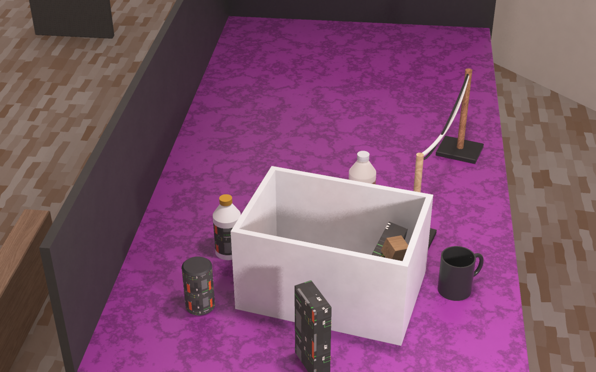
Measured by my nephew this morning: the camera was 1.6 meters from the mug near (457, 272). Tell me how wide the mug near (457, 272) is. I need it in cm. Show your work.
Distance from the camera ≈ 160.0 cm (your figure)
Edge pixels: (440, 266), (472, 280)
Apparent size = √((472 − 440)² + (280 − 266)²) = 35 px
Focal length ≈ 920 px
True size = distance from the camera × apparent size / focal length = 160.0 × 35 / 920 = 6.1 cm
